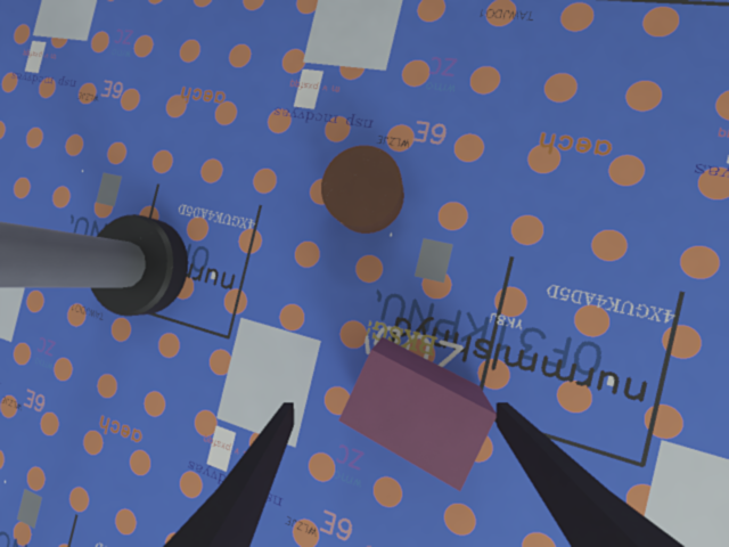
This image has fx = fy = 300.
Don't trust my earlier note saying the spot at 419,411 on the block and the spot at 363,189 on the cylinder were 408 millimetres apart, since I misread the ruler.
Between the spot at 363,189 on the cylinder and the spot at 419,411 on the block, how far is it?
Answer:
roughly 152 millimetres
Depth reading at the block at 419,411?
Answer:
roughly 179 millimetres
